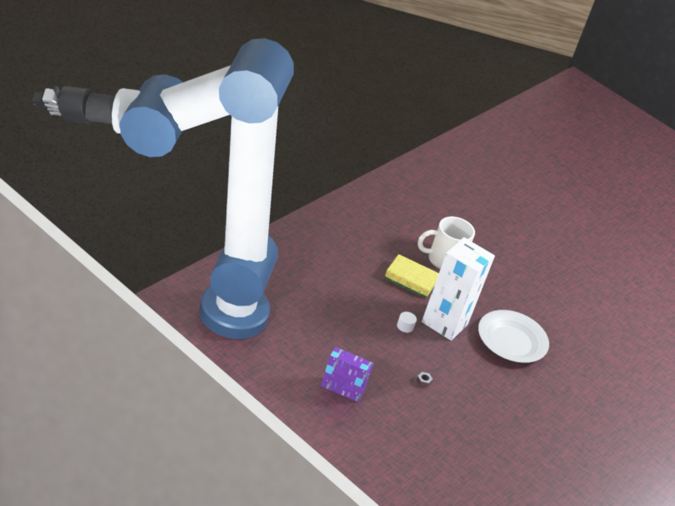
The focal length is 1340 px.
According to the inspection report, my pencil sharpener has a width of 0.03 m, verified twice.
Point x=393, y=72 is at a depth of 5.04 m.
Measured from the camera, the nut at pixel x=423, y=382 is 2.56 m away.
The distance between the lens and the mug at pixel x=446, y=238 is 2.79 m.
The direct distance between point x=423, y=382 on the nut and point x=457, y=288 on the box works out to 0.2 m.
